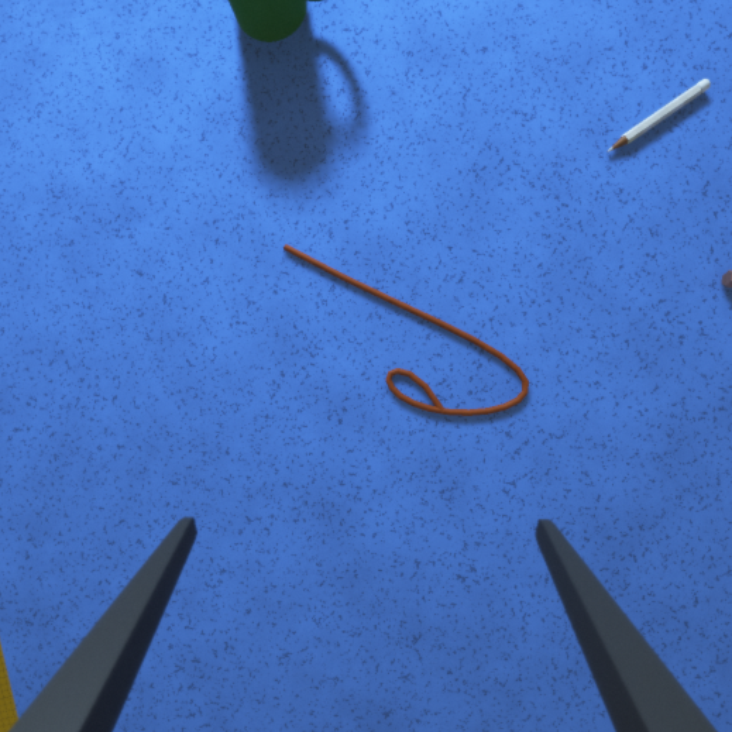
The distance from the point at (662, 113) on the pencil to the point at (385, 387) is 12.6 in.
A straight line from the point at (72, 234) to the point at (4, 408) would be 6.6 in long.
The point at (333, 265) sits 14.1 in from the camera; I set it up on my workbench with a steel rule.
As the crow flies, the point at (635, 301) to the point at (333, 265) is 10.1 in.
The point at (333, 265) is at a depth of 14.1 in.
